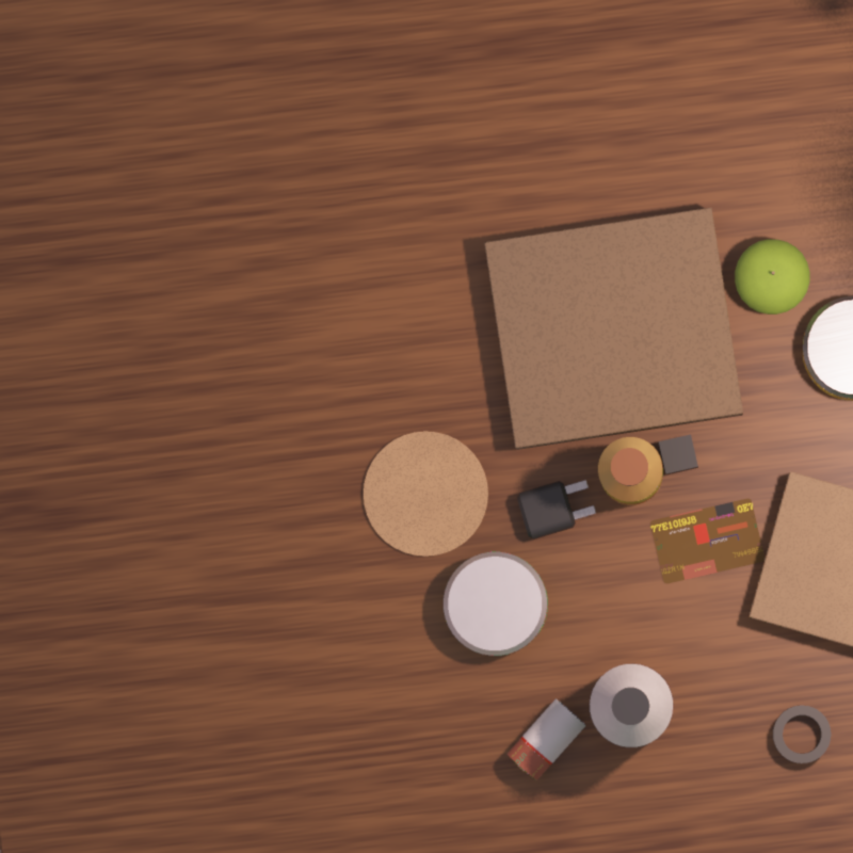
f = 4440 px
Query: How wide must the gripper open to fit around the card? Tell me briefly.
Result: About 0.05m across.
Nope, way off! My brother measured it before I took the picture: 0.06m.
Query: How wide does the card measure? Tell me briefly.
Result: 0.06m wide.
